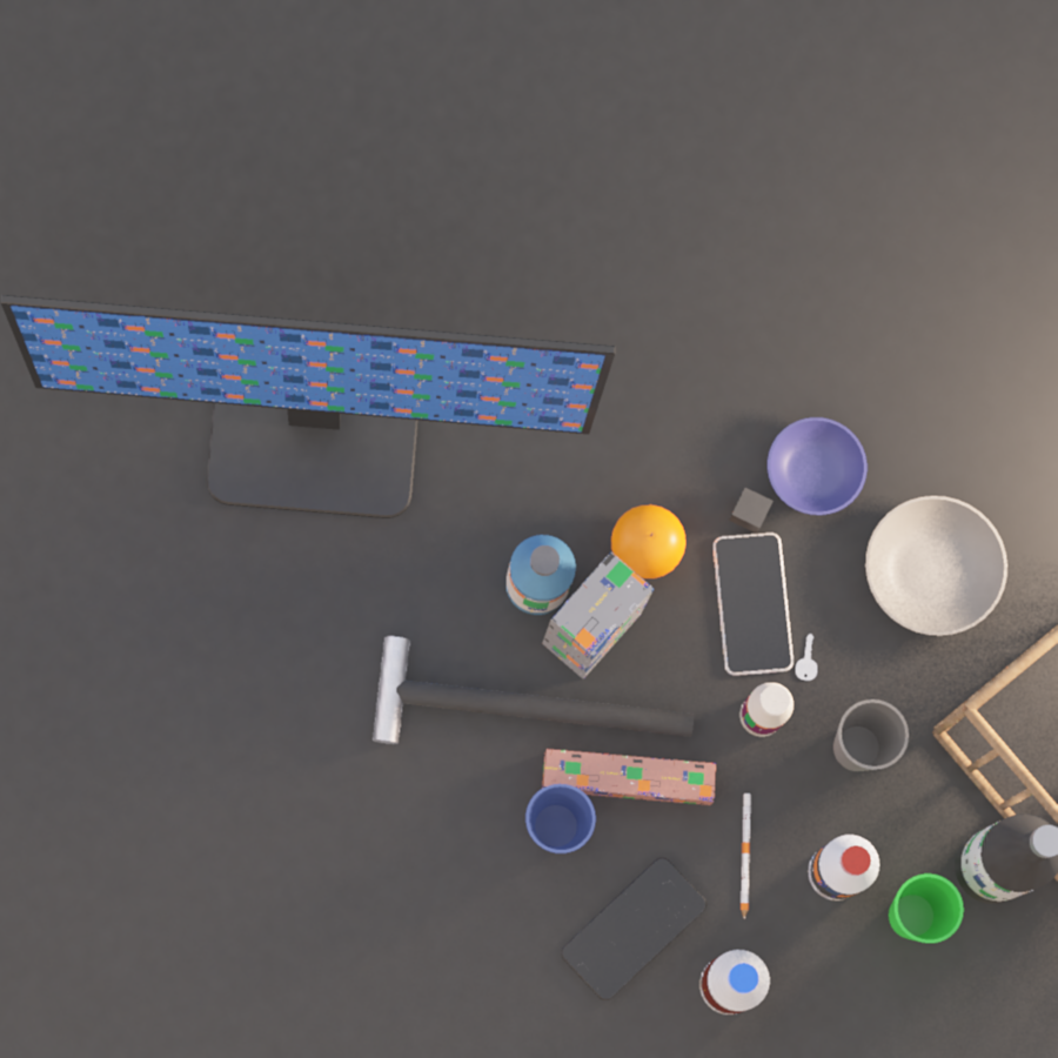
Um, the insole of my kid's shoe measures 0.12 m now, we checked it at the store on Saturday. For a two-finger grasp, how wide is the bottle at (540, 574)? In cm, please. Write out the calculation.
Depth ≈ 350.5 cm
Endpoints: (510, 565), (570, 585)
Apparent size = √((570 − 510)² + (585 − 565)²) = 63 px
Focal length ≈ 3390 px
Real size = depth × apparent size ÷ focal length = 350.5 × 63 ÷ 3390 = 6.5 cm
